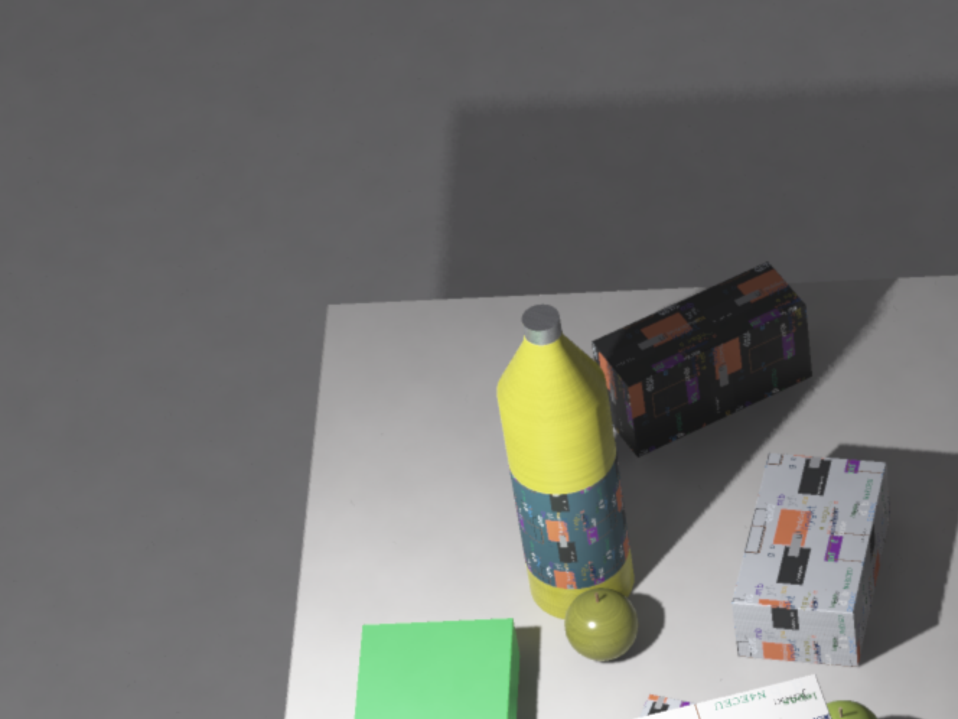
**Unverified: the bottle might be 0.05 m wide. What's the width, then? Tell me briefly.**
Around 0.09 m, I'd say.

